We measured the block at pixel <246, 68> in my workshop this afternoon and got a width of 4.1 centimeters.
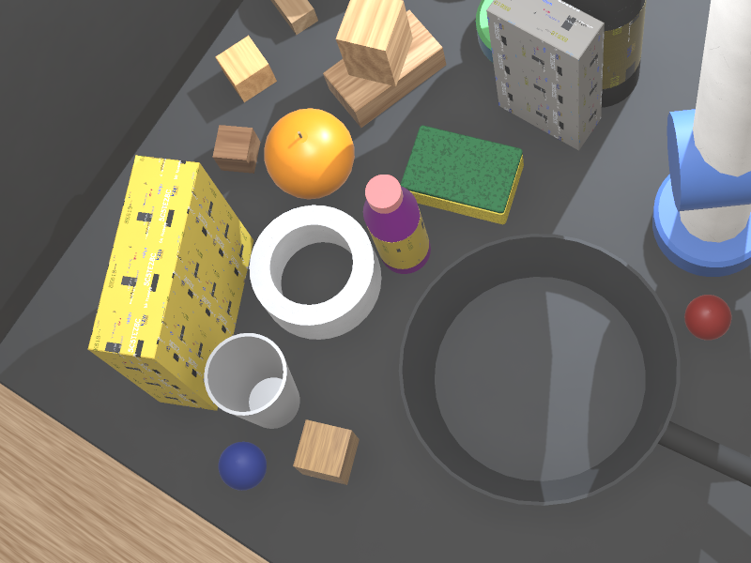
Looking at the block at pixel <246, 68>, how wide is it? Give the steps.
Physical size ≈ 4.1 cm (given)
There's nothing to calculate: the width is 4.1 cm.
